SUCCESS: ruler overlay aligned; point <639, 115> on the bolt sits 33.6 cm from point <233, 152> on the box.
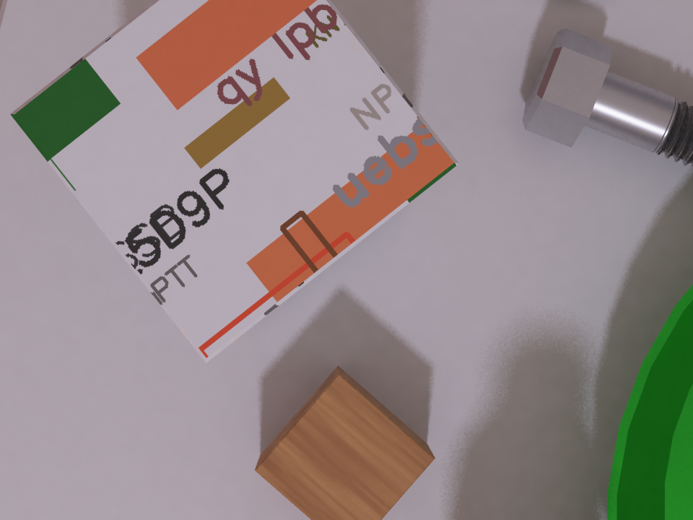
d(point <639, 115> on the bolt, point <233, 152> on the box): 33.6 cm
